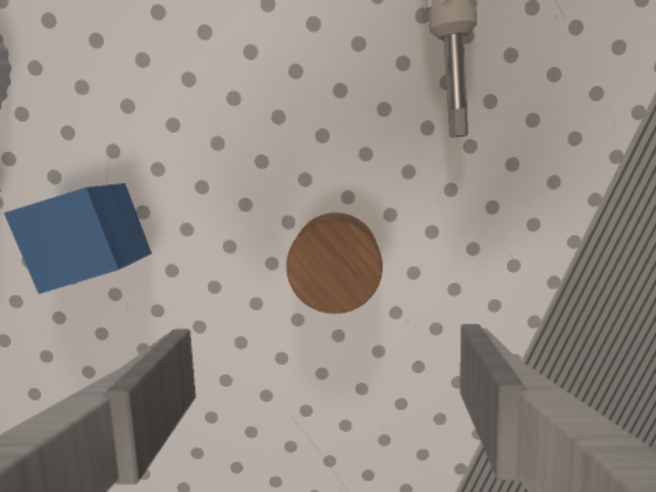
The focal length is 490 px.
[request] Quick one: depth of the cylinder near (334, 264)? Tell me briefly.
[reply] 17.4 centimetres or so.
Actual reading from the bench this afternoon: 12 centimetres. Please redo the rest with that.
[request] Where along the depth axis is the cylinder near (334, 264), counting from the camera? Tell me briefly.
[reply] 12 centimetres, as you mentioned.
